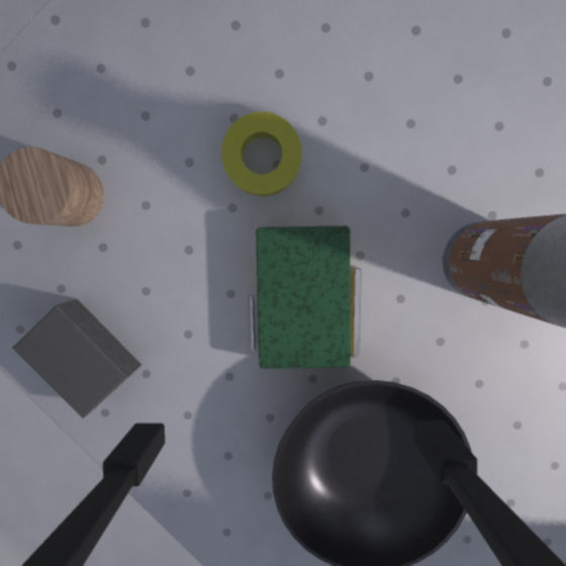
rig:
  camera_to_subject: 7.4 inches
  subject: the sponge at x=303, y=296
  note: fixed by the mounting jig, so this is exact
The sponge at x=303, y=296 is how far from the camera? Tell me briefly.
7.4 inches, going by the figure you gave.
